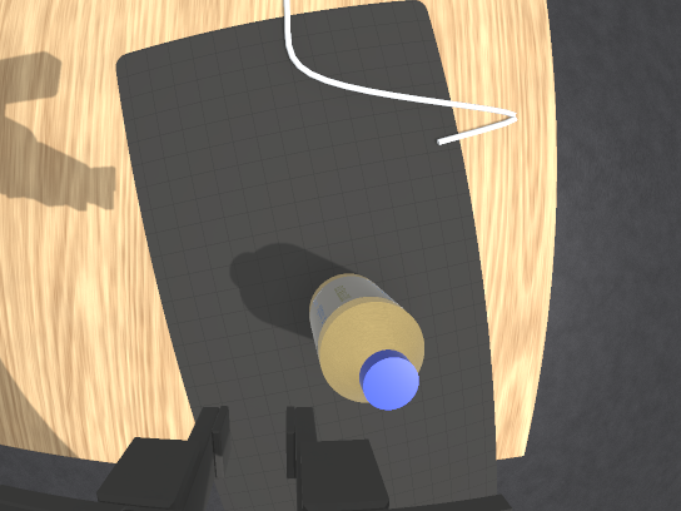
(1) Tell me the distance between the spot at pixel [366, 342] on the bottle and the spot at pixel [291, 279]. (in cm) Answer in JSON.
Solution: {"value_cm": 14.5}
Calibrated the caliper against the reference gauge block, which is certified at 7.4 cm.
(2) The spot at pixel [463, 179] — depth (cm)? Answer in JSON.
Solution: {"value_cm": 39.5}
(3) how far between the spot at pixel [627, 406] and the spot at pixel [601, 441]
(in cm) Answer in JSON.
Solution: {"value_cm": 15.4}
